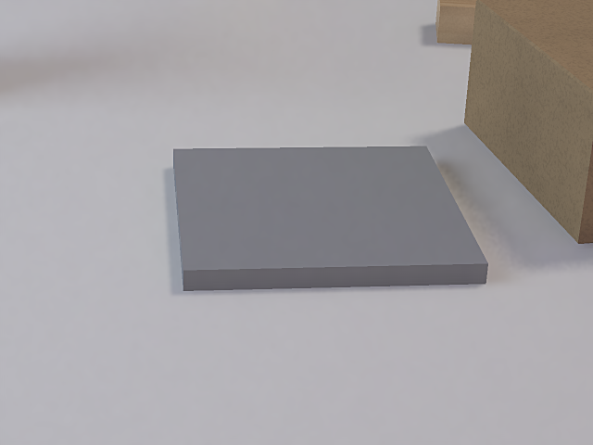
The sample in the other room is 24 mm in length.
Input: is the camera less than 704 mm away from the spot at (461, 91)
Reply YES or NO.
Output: YES.
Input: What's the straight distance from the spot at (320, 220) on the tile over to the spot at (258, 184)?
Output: 36 mm.
